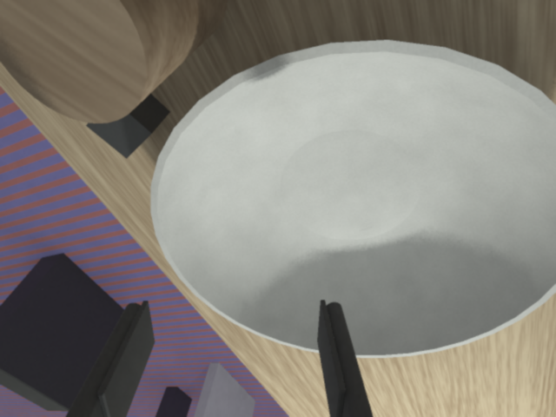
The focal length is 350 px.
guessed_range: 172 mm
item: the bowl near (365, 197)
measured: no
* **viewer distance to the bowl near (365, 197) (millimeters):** 188
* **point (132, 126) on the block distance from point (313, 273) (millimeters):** 132
